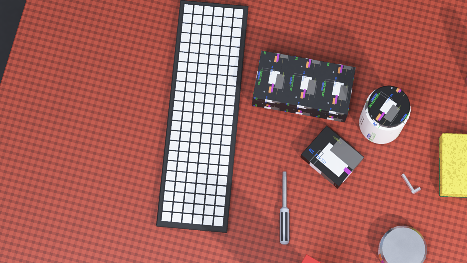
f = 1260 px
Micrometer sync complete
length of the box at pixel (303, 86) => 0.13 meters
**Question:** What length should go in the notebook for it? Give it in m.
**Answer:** 0.13 meters

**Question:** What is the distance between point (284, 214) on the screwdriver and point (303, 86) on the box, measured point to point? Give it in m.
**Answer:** approx. 0.17 meters

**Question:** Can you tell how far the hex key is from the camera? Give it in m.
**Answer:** approx. 1.72 meters

